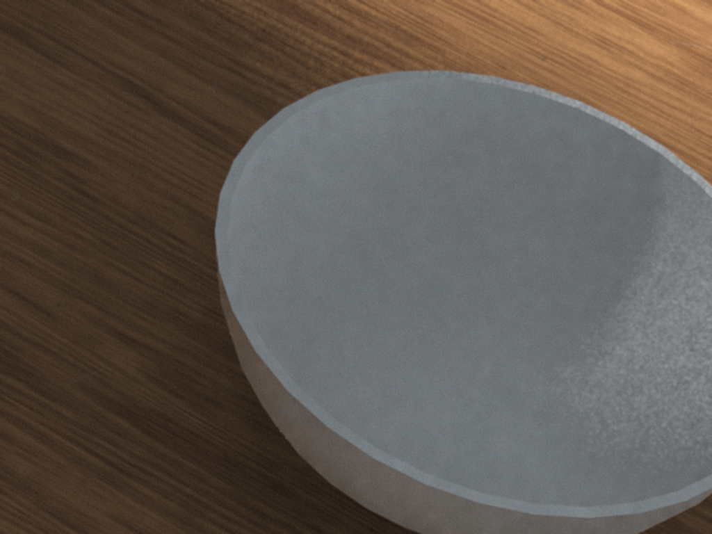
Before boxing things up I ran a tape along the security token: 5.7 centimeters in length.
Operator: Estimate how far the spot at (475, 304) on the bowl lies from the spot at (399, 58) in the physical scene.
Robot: 10.2 centimeters
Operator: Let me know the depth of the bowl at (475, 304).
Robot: 63.2 centimeters
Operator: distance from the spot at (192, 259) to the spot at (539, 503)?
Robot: 11.2 centimeters
